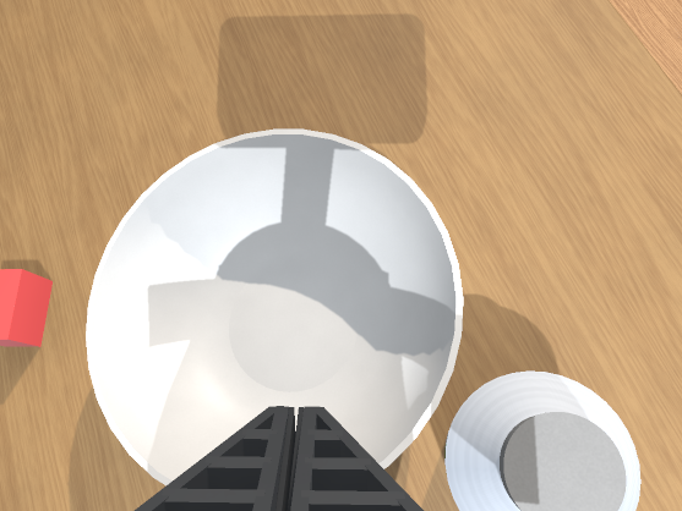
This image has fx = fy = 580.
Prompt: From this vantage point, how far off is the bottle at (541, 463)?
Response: approximately 15.3 cm

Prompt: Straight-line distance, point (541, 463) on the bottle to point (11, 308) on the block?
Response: approximately 29 cm

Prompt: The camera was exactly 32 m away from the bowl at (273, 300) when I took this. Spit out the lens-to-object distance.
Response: I think there's been a mix-up: it looks like 31.8 cm, not 32 m.

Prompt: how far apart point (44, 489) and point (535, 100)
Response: approximately 34.9 cm

